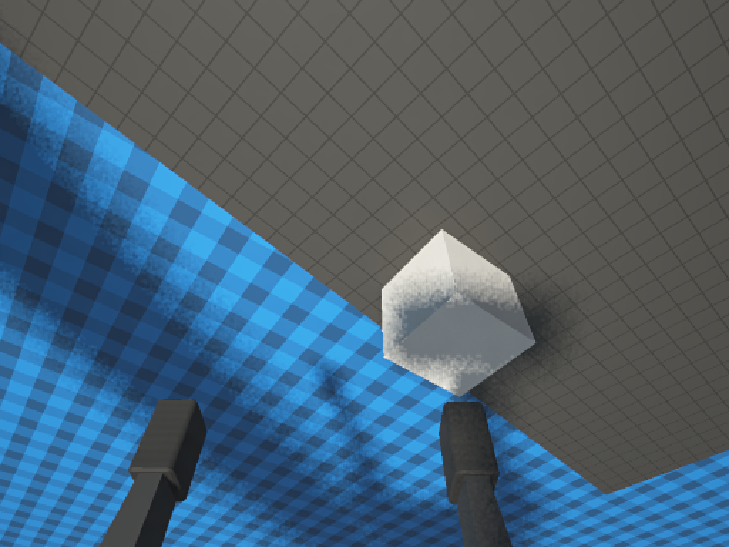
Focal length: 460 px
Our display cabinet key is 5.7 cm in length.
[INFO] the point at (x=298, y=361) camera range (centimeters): 22.2
